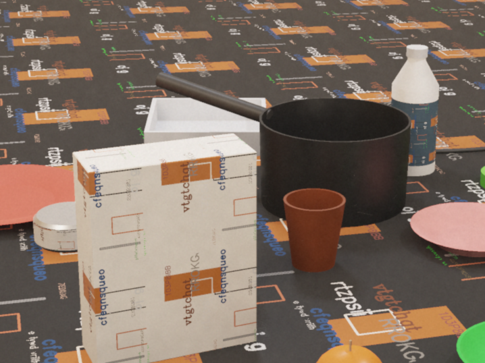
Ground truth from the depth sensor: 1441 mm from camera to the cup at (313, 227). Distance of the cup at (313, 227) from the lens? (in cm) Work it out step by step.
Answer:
Distance from the camera ≈ 144.1 cm (given)
So the depth is 144.1 cm.
